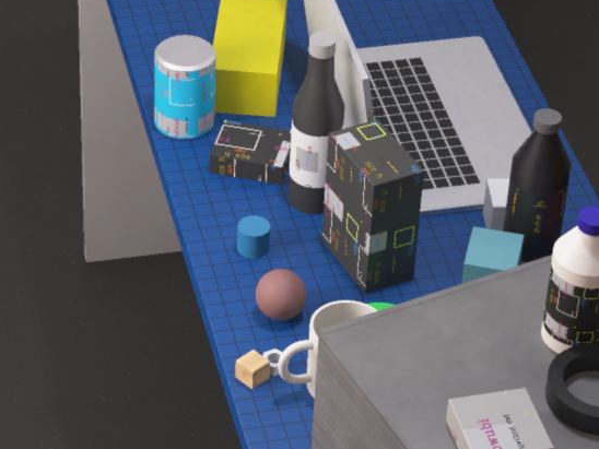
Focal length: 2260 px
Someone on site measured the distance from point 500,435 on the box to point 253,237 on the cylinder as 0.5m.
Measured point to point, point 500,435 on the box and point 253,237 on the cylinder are 0.5m apart.
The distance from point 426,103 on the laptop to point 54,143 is 1m.
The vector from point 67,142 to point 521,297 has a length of 1.4m.
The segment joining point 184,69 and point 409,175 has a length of 0.3m.
